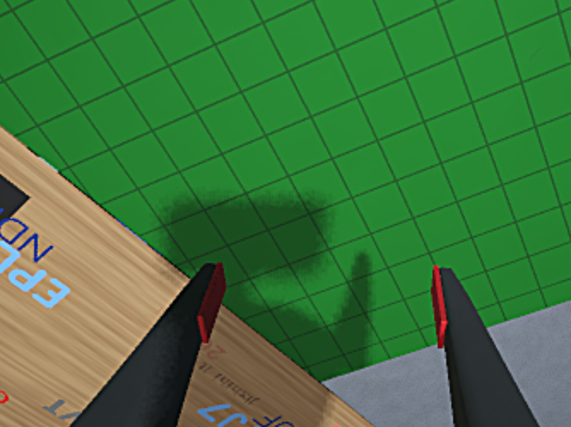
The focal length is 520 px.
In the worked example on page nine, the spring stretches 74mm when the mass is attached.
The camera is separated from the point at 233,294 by 267mm.
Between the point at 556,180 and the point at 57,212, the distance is 224mm.
